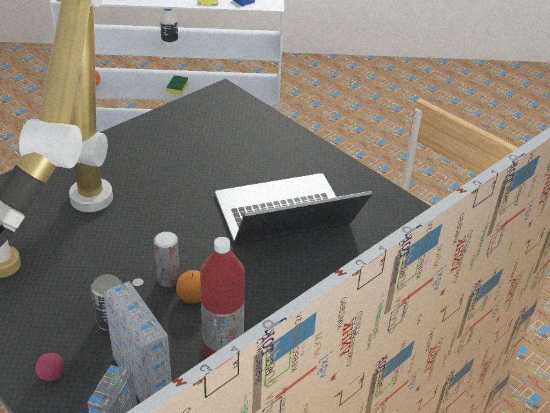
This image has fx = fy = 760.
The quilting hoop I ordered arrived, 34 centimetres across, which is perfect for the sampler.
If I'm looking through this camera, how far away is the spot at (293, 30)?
I'd say 444 centimetres.

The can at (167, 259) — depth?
The can at (167, 259) sits about 172 centimetres away.

